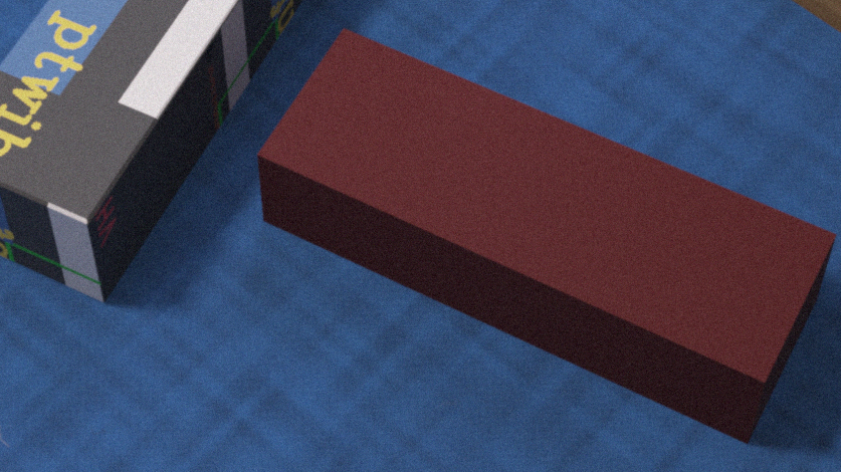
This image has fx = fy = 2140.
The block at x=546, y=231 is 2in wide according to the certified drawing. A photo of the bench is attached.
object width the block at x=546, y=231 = 2in
